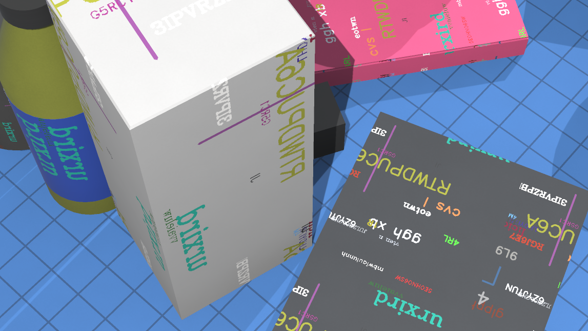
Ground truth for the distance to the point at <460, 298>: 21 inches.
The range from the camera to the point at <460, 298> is 21 inches.
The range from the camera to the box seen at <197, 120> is 16.1 inches.
